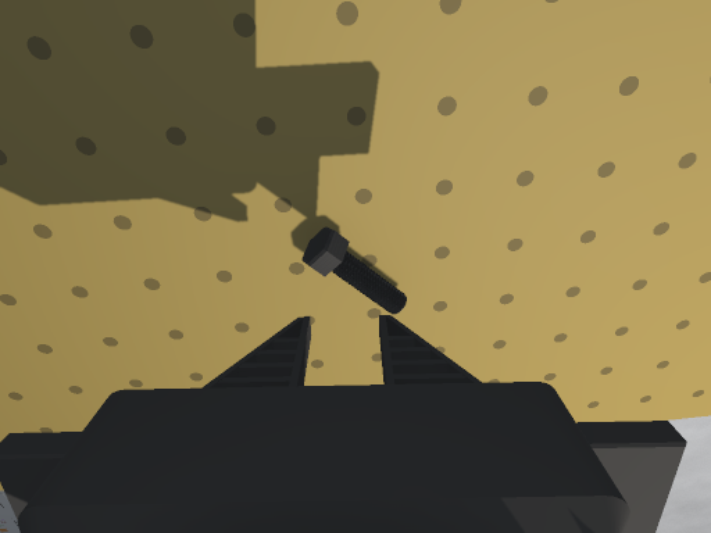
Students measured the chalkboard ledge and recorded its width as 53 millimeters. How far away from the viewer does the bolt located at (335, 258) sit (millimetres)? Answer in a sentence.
Relative to the camera, the bolt located at (335, 258) sits at a depth of 159 millimeters.

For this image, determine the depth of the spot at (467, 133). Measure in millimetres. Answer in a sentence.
Seen from the camera, the spot at (467, 133) lies at a depth of 150 millimeters.

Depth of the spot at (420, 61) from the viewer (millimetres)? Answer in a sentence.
Along the camera's viewing axis, the spot at (420, 61) is 136 millimeters out.

